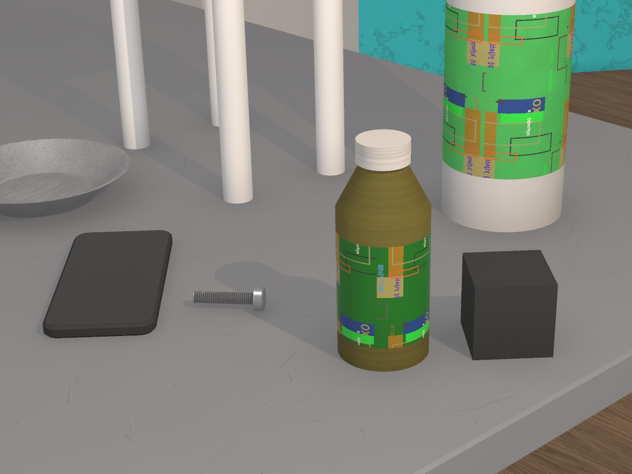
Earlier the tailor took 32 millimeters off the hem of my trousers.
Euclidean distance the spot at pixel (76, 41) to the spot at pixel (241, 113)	539 millimeters.
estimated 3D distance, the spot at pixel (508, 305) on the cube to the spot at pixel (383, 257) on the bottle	80 millimeters.
